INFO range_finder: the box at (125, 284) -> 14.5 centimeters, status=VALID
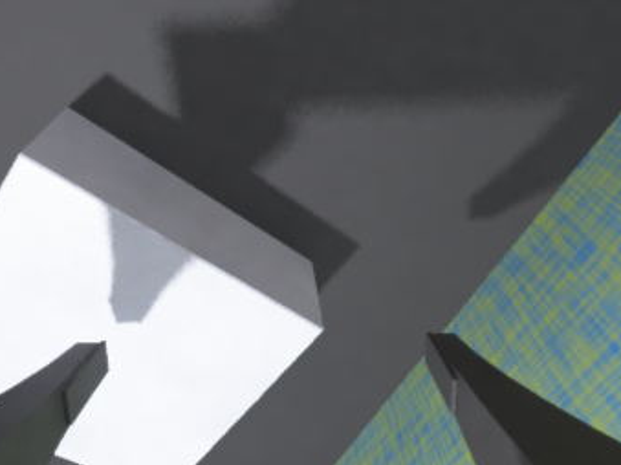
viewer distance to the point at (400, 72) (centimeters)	16.5
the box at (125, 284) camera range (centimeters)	14.5
